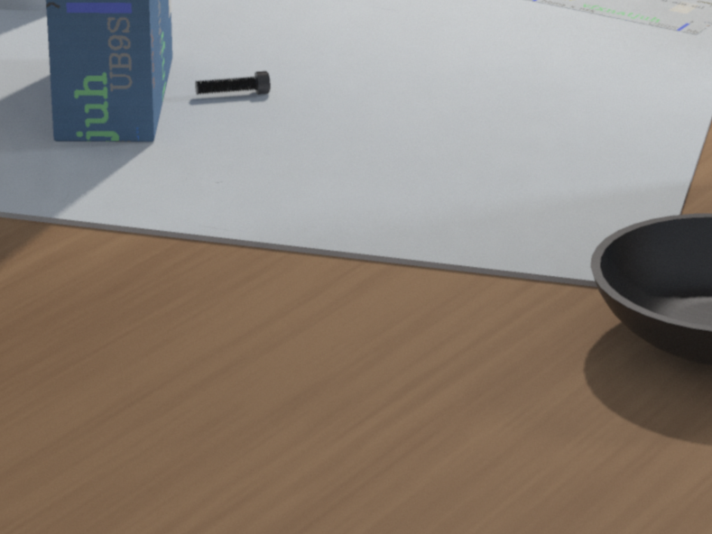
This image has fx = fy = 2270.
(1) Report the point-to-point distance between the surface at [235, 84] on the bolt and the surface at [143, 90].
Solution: Roughly 6cm.
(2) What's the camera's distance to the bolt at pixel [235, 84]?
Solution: 90.4cm, roughly.
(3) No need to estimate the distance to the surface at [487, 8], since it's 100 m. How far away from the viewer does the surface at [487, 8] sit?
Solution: About 100.6cm, going by the photo. Is 100 m a typo?
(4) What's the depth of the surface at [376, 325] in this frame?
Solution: The depth is 73.1cm.
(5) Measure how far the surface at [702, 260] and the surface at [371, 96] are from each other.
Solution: Somewhere around 20.4cm.
